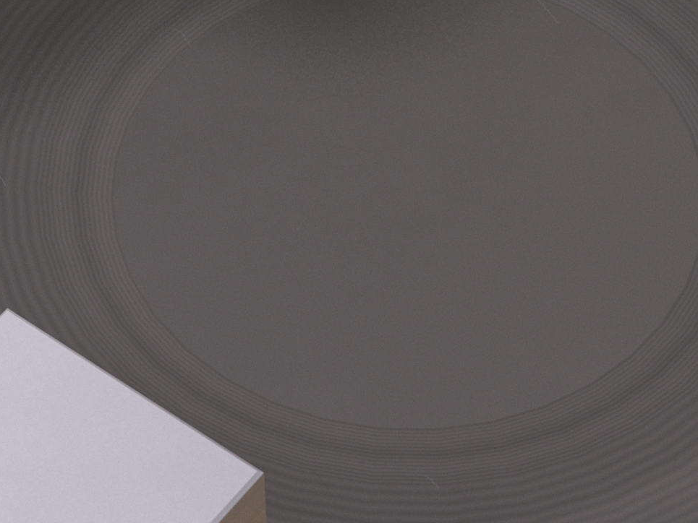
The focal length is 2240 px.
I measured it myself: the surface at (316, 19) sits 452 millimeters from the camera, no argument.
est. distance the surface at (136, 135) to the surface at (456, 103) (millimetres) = 63
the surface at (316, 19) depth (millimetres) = 452
